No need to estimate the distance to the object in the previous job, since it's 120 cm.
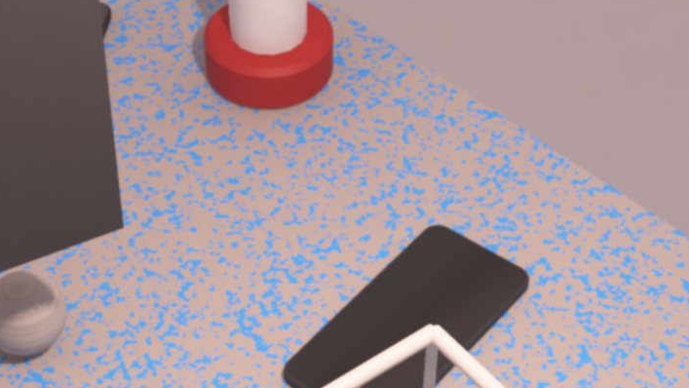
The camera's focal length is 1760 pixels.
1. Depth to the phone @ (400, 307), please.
Roughly 102.4 cm from the viewpoint.
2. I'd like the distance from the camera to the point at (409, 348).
I'd estimate 81.9 cm.
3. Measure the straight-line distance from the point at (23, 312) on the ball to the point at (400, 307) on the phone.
About 21.7 cm apart.
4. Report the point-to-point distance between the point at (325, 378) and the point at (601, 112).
Close to 132.2 cm.
